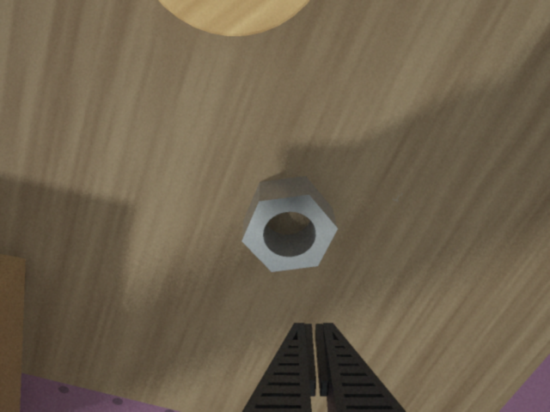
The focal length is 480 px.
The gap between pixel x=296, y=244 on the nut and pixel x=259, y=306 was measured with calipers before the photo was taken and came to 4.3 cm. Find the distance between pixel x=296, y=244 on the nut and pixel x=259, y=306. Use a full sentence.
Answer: Between pixel x=296, y=244 on the nut and pixel x=259, y=306, the distance is 4.3 cm.
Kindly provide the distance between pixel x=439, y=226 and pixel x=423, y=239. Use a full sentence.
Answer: The distance from pixel x=439, y=226 to pixel x=423, y=239 is 0.9 cm.
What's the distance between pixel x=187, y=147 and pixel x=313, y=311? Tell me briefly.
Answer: Straight-line distance, pixel x=187, y=147 to pixel x=313, y=311: 9.5 cm.
